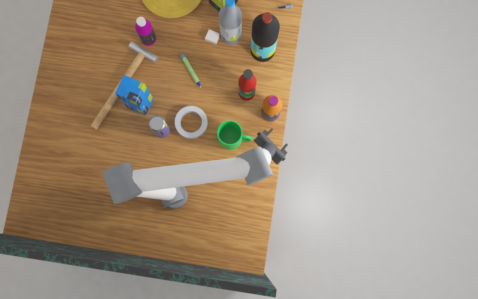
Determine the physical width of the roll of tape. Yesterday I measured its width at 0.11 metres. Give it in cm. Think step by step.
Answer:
Real span ≈ 11.0 cm (given)
So the width is 11.0 cm.
